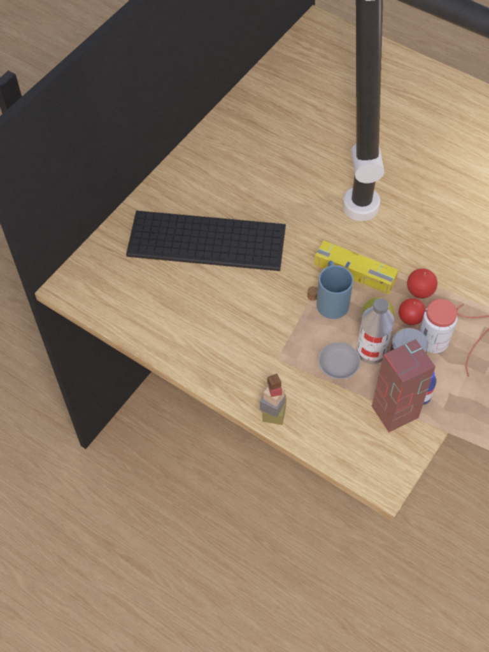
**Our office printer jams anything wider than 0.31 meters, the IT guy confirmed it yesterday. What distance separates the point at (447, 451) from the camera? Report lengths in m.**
~2.86 meters

